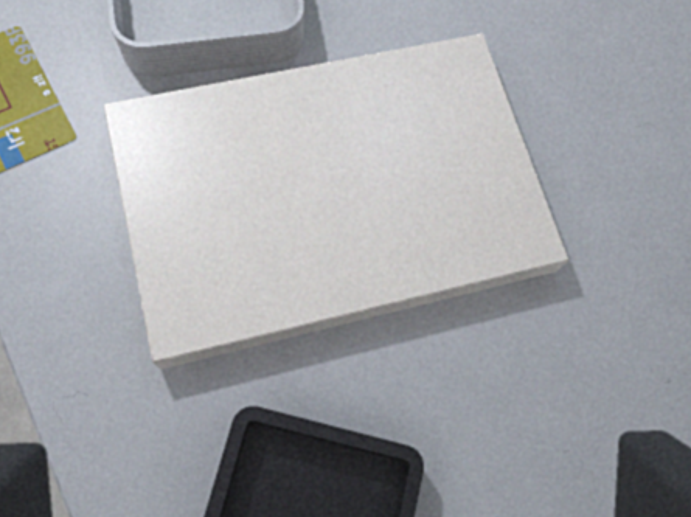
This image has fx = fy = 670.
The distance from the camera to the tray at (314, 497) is 13 inches.
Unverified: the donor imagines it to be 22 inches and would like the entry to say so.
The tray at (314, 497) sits 13 inches from the camera.
